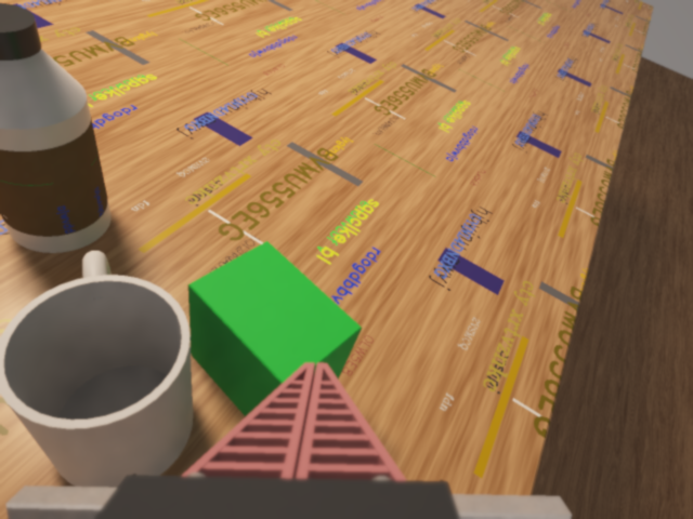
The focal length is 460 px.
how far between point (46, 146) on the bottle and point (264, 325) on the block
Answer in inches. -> around 5.9 inches
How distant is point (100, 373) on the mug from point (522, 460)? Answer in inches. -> around 9.5 inches
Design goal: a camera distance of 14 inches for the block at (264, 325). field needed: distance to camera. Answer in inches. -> around 8.2 inches
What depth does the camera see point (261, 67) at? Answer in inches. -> around 19.7 inches
